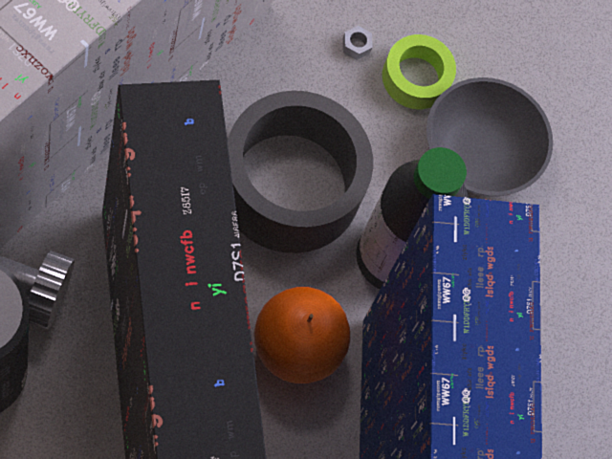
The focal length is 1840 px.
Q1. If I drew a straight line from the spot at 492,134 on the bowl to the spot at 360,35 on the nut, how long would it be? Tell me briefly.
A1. Around 11.6 cm, point to point.

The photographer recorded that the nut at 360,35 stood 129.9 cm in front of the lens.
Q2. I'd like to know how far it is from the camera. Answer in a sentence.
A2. It's 129.9 cm away.

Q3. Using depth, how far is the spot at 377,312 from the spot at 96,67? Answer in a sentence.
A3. It comes to 24 cm.

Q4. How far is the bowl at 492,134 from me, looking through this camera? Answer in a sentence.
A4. It's 128.8 cm away.

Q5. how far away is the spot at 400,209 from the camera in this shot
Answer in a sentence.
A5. The depth is 113.7 cm.

